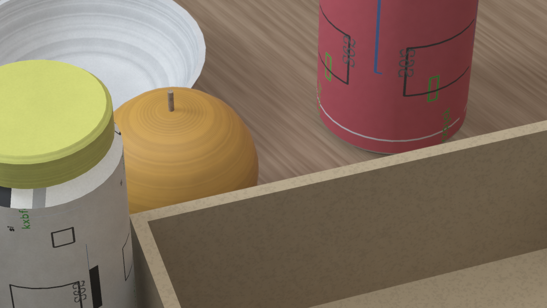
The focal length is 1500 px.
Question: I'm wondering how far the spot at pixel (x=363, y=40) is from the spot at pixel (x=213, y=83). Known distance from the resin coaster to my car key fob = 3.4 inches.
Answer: ~4.4 inches

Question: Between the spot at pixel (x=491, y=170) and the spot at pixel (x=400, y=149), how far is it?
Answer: ~3.7 inches

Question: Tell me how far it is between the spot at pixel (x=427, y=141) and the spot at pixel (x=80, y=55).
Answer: ~7.4 inches

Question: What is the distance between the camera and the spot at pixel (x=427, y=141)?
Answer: ~28.2 inches

